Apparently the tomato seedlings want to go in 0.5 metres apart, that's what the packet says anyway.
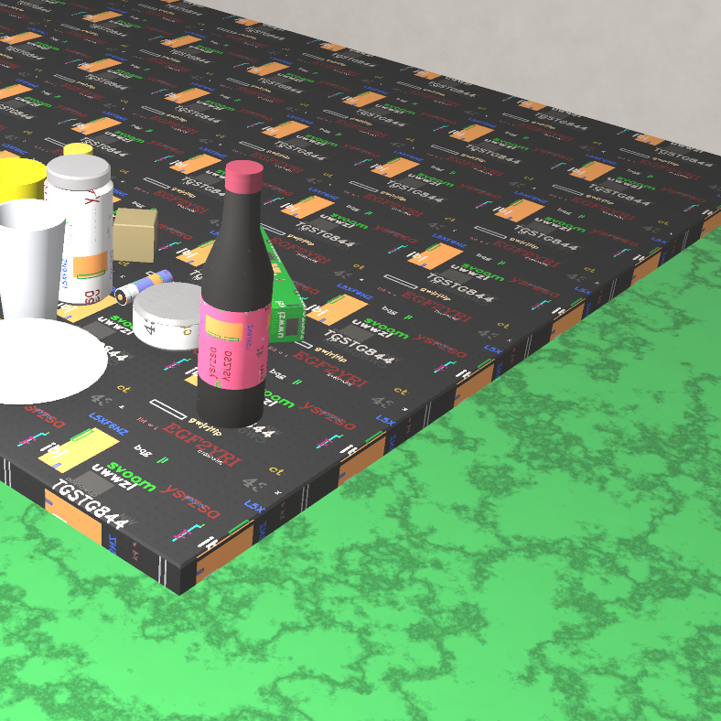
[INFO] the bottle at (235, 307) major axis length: 0.24 metres.
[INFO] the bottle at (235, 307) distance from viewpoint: 1.09 metres.
